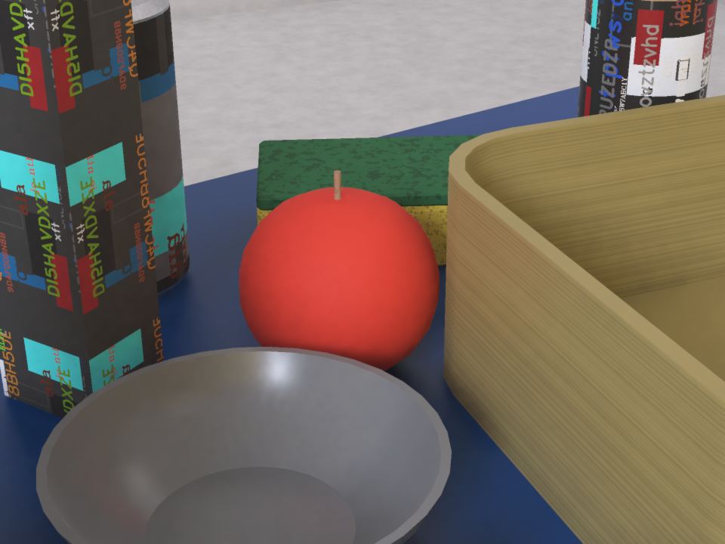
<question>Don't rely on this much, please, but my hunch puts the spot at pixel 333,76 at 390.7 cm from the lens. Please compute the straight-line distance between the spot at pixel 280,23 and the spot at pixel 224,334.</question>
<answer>349.7 cm.</answer>
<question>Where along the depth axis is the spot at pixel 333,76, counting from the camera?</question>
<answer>342.7 cm.</answer>
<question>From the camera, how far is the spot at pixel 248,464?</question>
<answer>41.1 cm.</answer>
